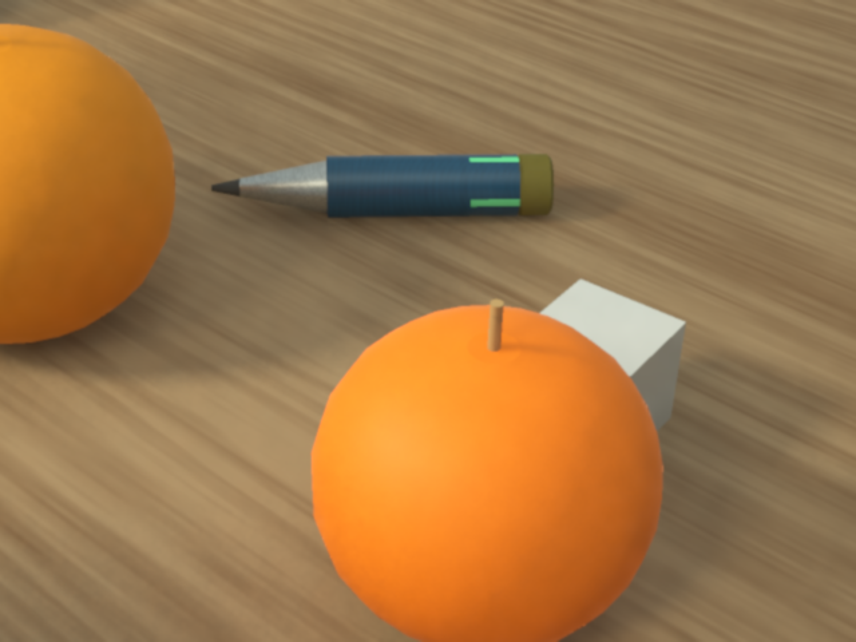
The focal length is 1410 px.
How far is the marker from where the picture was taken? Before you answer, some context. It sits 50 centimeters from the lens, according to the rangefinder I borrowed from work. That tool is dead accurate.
50 centimeters.
